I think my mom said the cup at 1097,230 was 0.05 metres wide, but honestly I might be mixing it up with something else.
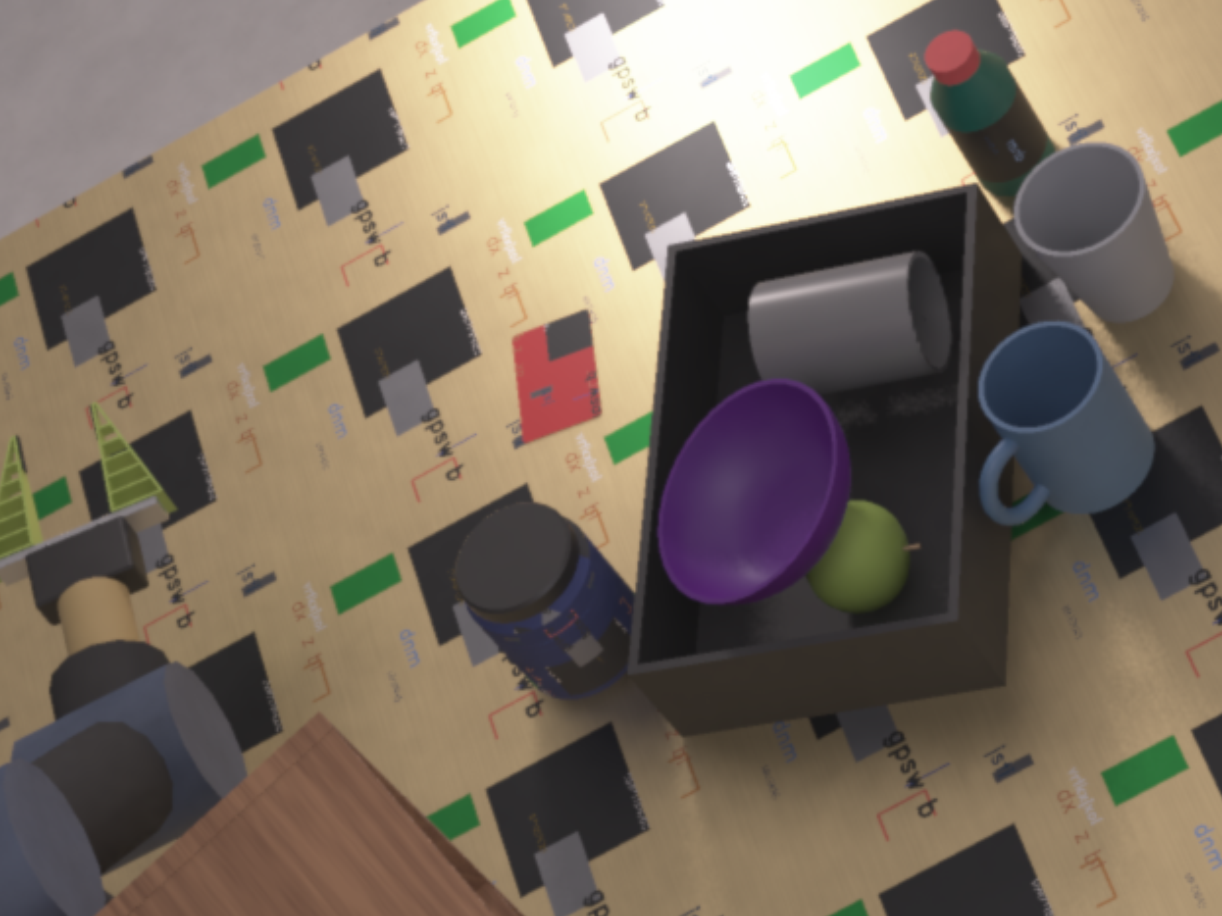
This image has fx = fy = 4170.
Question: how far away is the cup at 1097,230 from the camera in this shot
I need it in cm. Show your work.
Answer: Actual size ≈ 10.5 cm
Opposite edges: (1042, 161), (1167, 291)
Size in the image = sqrt((1167 - 1042)^2 + (291 - 161)^2) = 180 px
Distance from the camera = focal length * actual size / size in the image = 4170 * 10.5 / 180 = 243.2 cm
